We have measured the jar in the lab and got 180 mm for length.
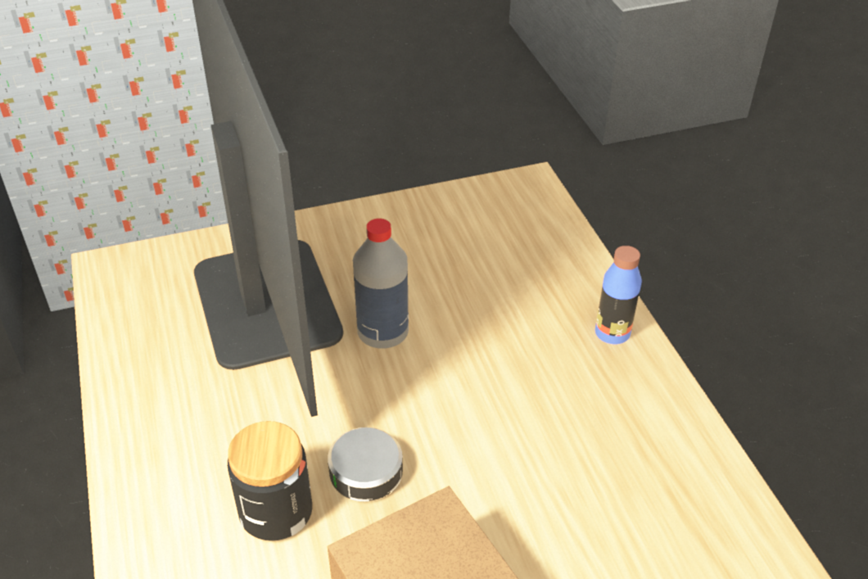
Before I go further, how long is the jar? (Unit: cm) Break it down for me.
Physical size = 18.0 cm (given)
No estimate is needed, so the answer is 18.0 cm.
